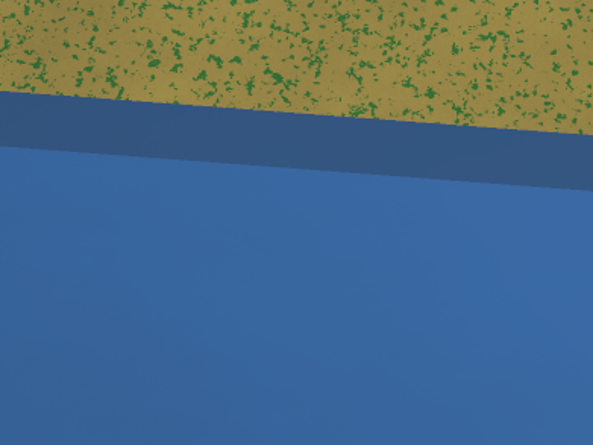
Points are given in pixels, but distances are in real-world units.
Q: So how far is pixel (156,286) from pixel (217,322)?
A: 18 mm.
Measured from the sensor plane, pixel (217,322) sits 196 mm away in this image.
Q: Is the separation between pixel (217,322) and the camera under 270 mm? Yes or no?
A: Yes.
